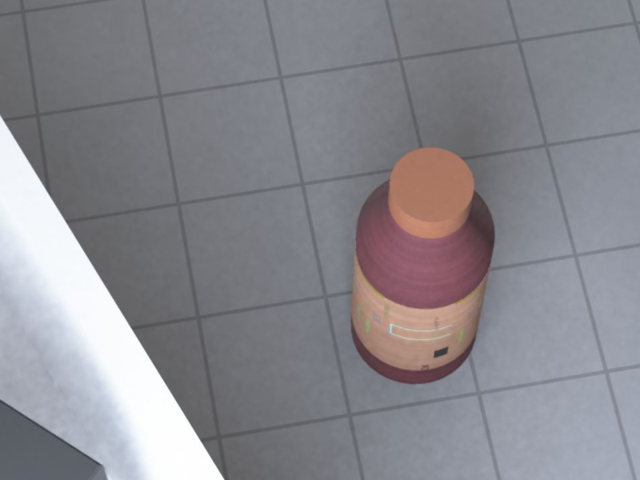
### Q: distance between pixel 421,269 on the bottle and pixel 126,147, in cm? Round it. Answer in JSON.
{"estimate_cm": 18}

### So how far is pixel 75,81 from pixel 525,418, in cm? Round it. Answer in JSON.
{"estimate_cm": 24}

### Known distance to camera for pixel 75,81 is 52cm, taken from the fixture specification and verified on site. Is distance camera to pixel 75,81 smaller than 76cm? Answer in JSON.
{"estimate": true}

